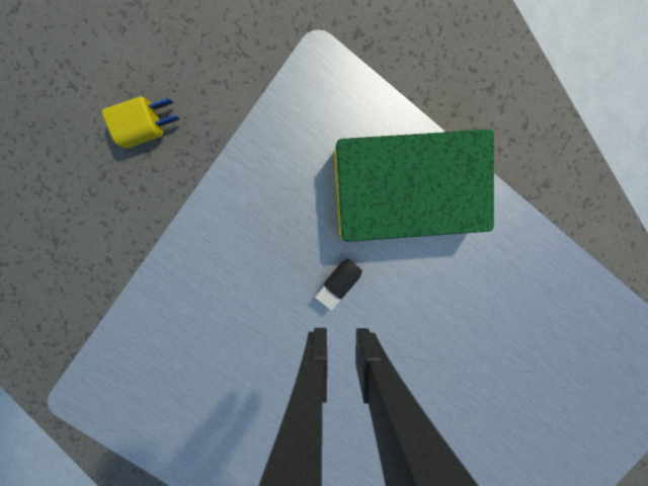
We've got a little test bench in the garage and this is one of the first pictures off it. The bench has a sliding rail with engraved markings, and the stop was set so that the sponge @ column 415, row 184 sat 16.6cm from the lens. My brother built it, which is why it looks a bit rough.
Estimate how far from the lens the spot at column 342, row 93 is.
It's 18.2cm away.
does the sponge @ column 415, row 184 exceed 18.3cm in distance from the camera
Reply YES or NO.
NO
